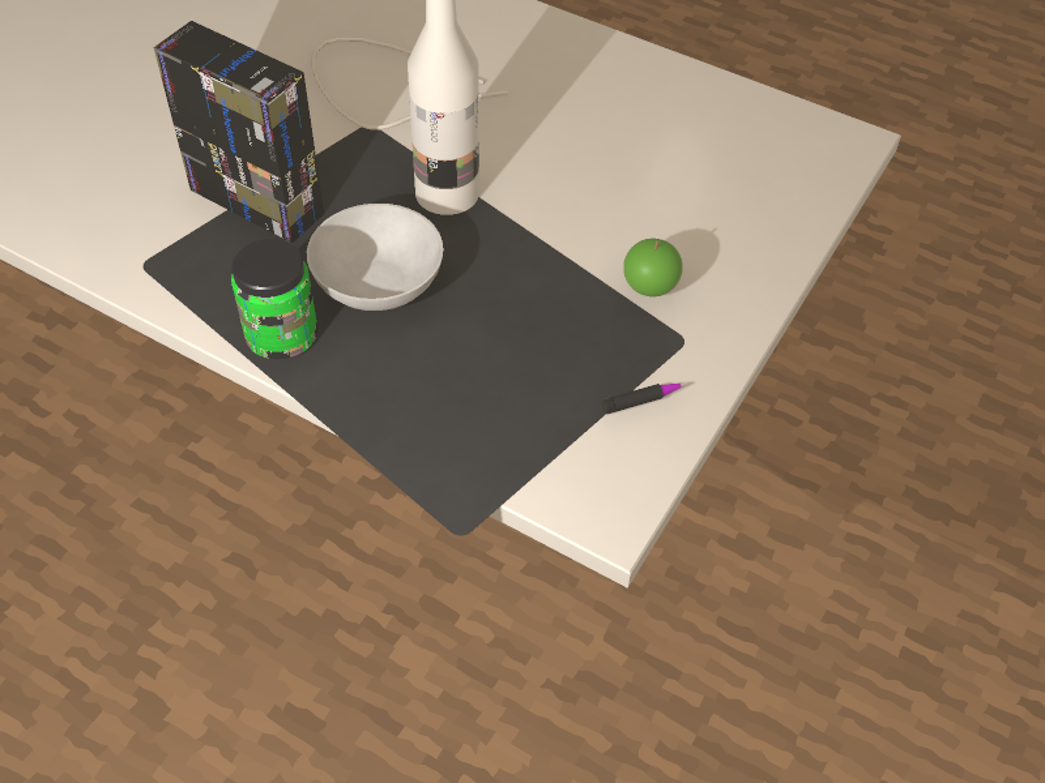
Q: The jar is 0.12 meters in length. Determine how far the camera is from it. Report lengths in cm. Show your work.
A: Physical size ≈ 12.0 cm, as given
Edge pixels: (261, 240), (288, 356)
Size in the image = √((288 − 261)² + (356 − 240)²) = 119 px
Focal length ≈ 1210 px
Depth = focal length × physical size ÷ size in the image = 1210 × 12.0 ÷ 119 = 122.0 cm
